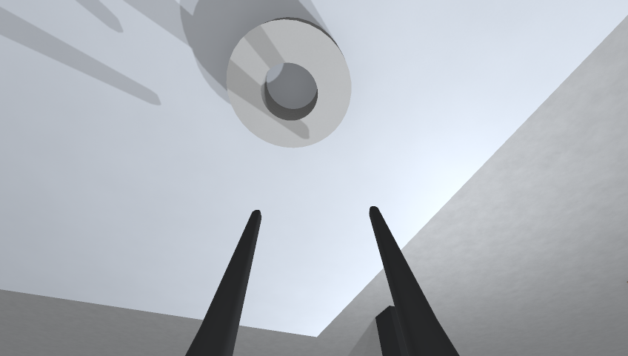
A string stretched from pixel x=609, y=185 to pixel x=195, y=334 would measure 278.5 cm.
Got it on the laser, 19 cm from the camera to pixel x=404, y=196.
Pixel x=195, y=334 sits 186.3 cm from the camera.
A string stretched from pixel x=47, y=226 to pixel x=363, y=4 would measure 31.3 cm.
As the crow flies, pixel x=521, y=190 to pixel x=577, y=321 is 160.9 cm.
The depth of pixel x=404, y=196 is 19 cm.
